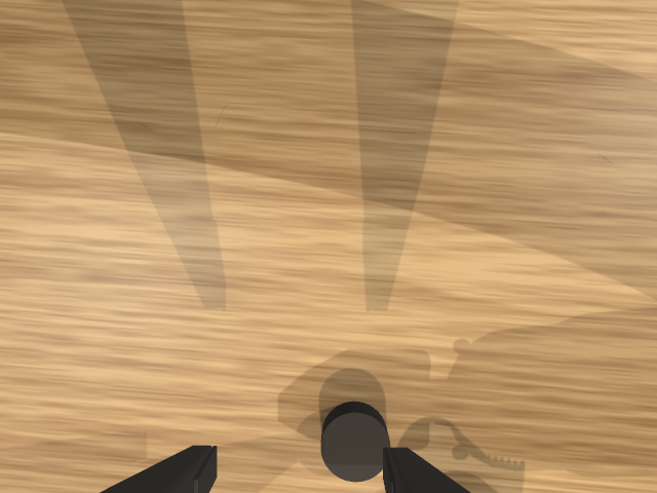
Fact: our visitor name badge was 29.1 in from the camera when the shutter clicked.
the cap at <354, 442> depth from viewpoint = 6.1 in
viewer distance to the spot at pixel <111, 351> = 6.6 in
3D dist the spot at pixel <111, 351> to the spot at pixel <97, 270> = 1.2 in
